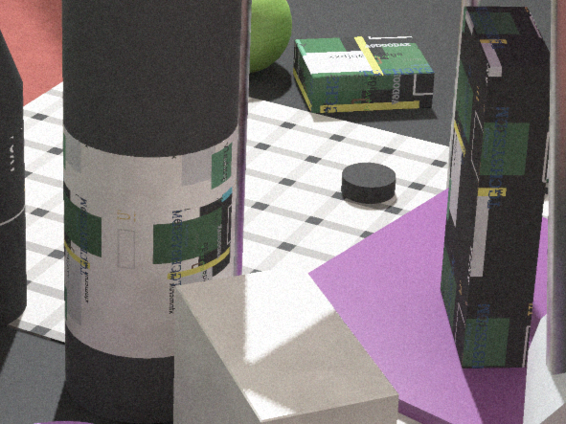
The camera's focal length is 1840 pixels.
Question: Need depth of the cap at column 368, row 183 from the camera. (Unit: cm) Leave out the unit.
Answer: 119.7

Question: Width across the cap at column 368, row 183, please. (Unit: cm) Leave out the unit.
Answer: 3.5

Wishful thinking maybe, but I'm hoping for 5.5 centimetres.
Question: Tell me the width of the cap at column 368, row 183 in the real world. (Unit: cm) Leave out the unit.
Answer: 3.5

